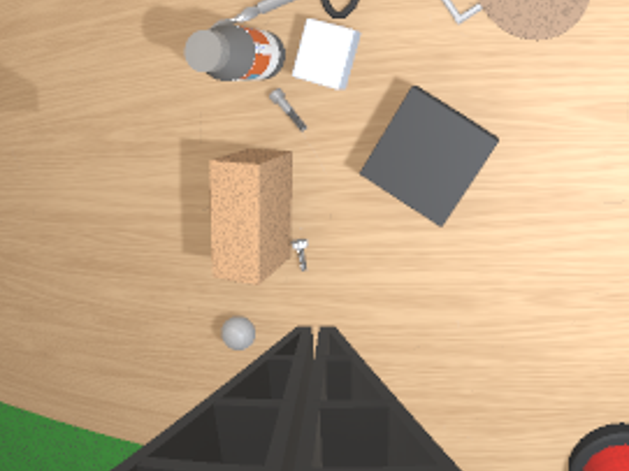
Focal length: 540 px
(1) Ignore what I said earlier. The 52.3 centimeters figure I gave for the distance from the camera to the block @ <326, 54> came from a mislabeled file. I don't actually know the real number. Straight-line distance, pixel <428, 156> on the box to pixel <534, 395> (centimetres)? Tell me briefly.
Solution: My estimate is 24.8 centimeters.
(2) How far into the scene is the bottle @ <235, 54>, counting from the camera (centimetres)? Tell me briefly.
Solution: Estimated at 37.1 centimeters.
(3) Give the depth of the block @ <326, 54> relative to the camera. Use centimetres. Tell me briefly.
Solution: Estimated at 41 centimeters.
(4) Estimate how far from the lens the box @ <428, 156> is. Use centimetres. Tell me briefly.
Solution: I'd estimate 40.1 centimeters.
